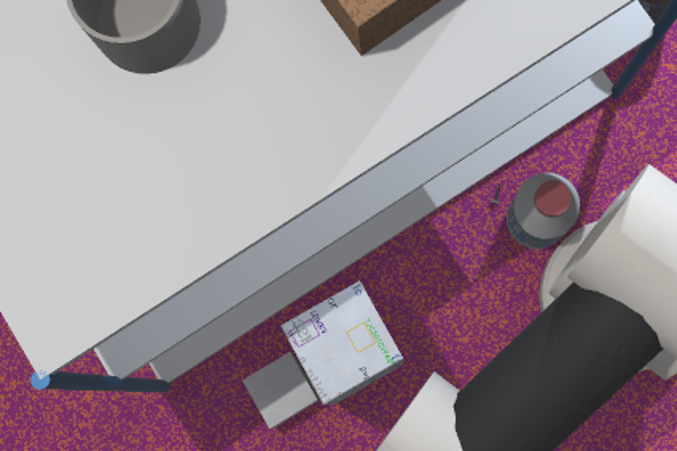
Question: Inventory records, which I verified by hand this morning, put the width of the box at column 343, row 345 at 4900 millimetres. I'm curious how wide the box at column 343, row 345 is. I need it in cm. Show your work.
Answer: 4900 millimetres can't be right, so I'll go by the picture.
Distance from the camera ≈ 105.8 cm
Edges: (302, 367), (383, 322)
Span in the image = sqrt((383 - 302)^2 + (367 - 322)^2) = 93 px
Focal length ≈ 1360 px
Physical span = distance from the camera * span in the image / focal length = 105.8 * 93 / 1360 = 7.2 cm
